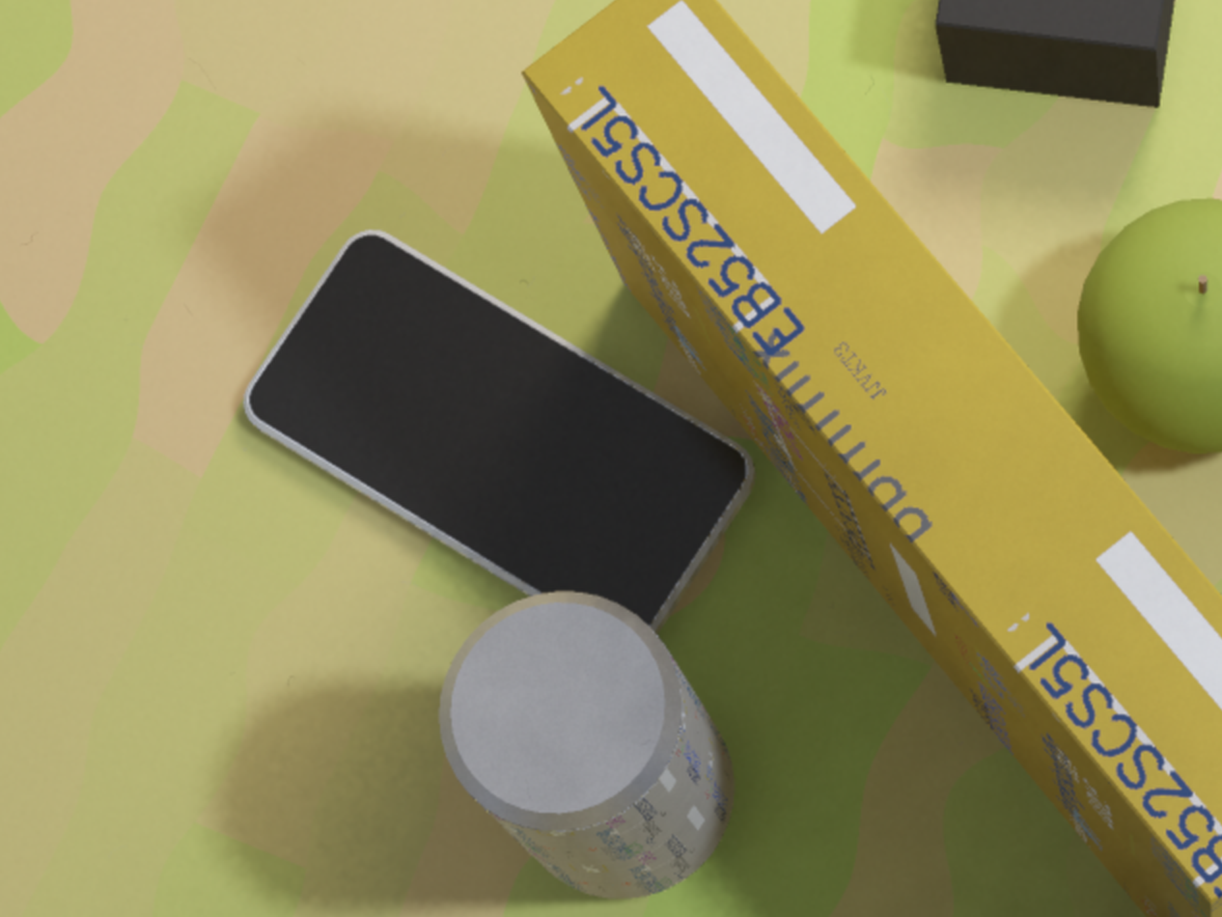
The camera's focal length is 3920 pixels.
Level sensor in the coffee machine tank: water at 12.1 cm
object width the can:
6.4 cm
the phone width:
7.1 cm
